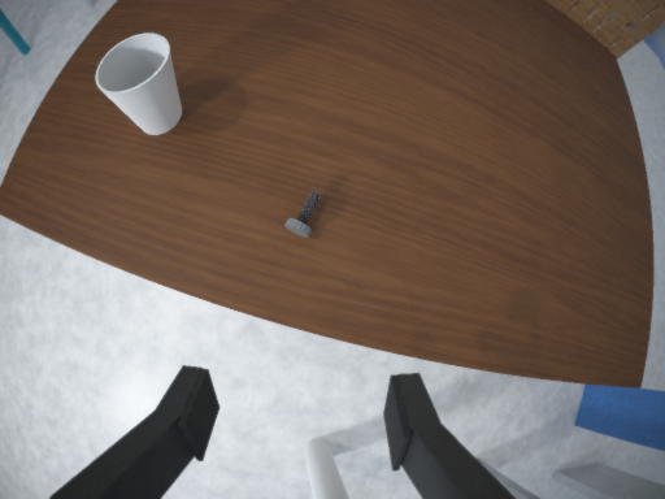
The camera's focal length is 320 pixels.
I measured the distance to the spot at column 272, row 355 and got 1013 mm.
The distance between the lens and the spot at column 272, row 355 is 1013 mm.
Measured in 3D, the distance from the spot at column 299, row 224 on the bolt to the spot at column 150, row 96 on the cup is 215 mm.
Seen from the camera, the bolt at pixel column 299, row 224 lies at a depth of 335 mm.
